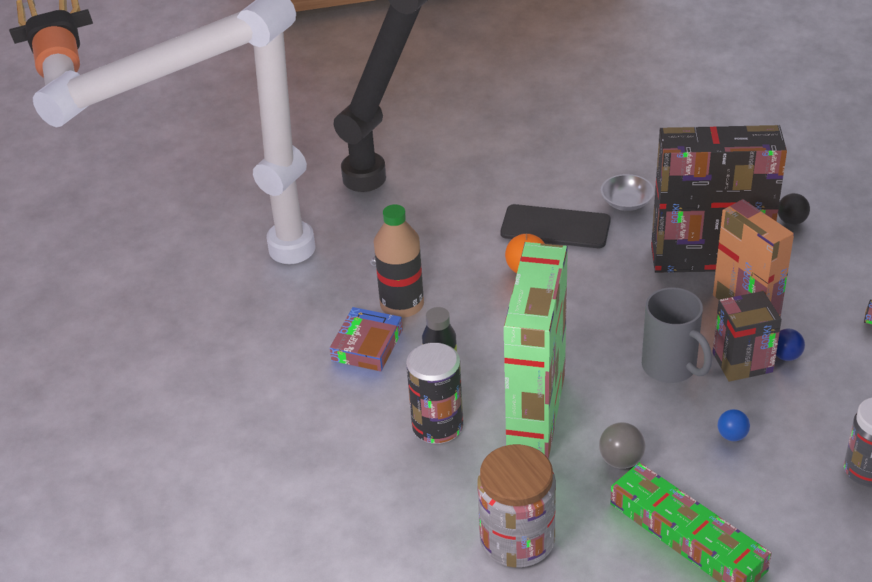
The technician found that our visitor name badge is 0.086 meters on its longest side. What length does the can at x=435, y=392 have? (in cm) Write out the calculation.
Distance ≈ 172.0 cm
Endpoints: (432, 342), (437, 442)
Size in the image = sqrt((437 - 432)^2 + (442 - 342)^2) = 100 px
Focal length ≈ 1380 px
Real size = distance * size in the image / focal length = 172.0 * 100 / 1380 = 12.5 cm
